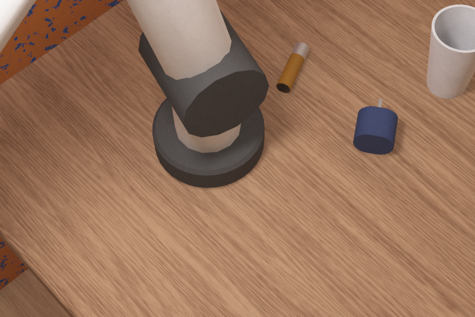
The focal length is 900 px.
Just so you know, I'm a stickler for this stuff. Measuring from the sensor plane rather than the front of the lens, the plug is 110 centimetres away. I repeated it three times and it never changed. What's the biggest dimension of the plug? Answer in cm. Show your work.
Distance from the camera ≈ 110.0 cm (as stated)
Opposite edges: (371, 153), (381, 98)
Span in pixels = √((381 - 371)² + (153 - 98)²) = 56 px
Actual span = distance from the camera × span in pixels / focal length = 110.0 × 56 / 900 = 6.8 cm
